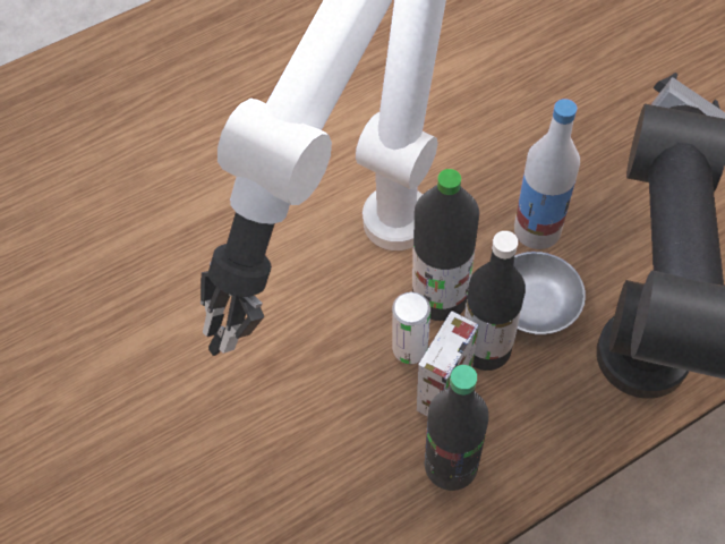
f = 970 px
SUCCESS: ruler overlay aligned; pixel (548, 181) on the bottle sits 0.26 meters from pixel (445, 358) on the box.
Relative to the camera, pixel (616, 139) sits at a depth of 1.38 meters.
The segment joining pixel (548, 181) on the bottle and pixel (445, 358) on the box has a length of 0.26 meters.
